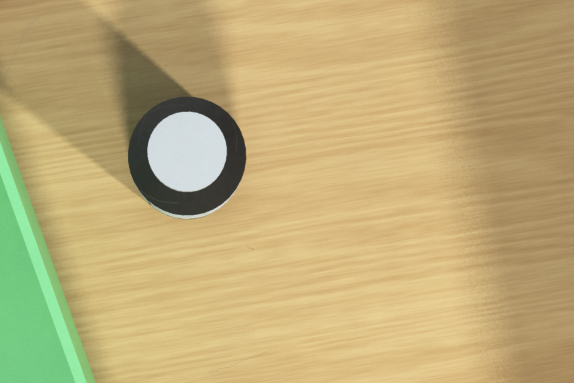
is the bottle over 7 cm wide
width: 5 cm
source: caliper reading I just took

no

